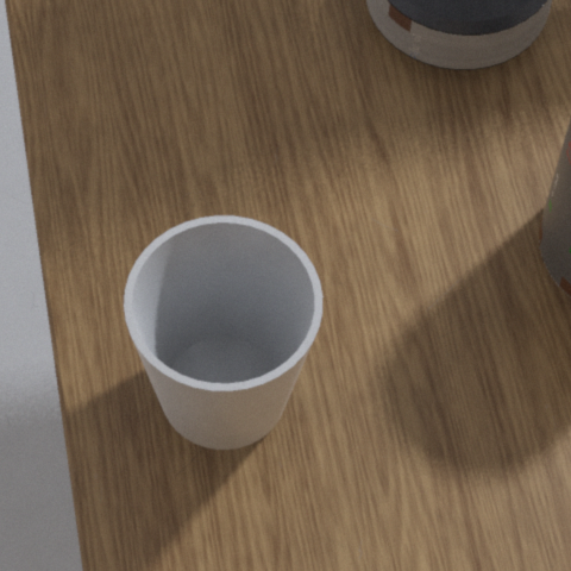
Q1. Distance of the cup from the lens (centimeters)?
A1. 76.3 cm

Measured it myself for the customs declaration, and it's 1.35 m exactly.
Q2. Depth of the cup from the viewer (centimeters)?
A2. 135 cm

